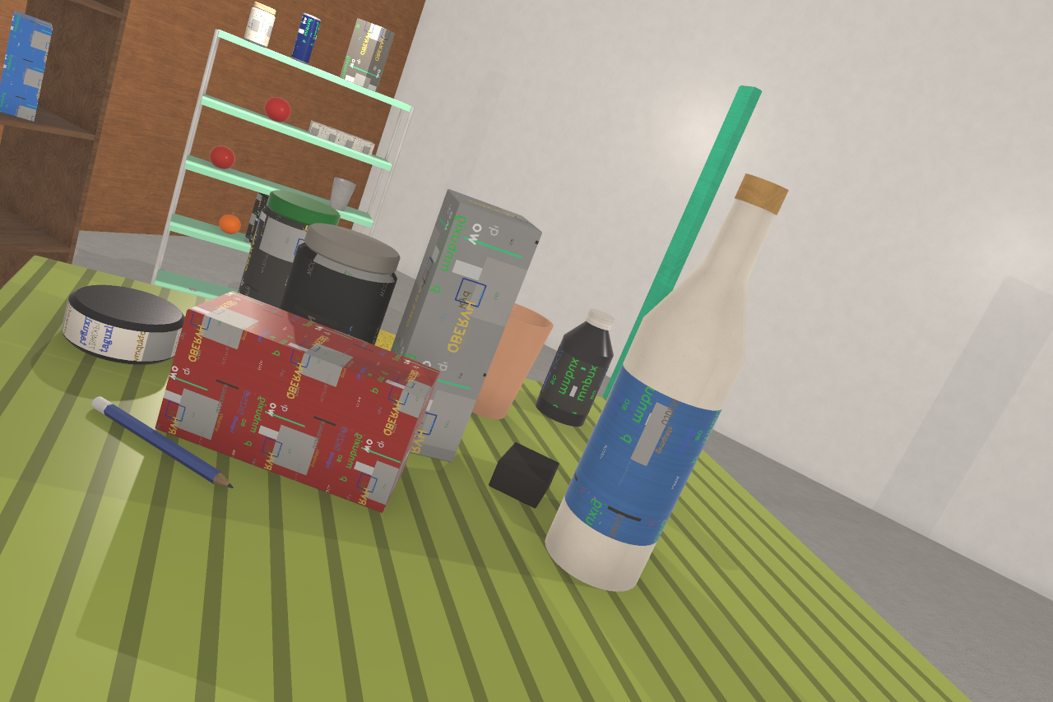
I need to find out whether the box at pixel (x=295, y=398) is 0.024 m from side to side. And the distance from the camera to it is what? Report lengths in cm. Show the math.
Actual size ≈ 10.8 cm
Edges: (265, 469), (319, 324)
Size in pixels = √((319 − 265)² + (469 − 324)²) = 155 px
Focal length ≈ 740 px
Distance = focal length × actual size / size in pixels = 740 × 10.8 / 155 = 51.6 cm
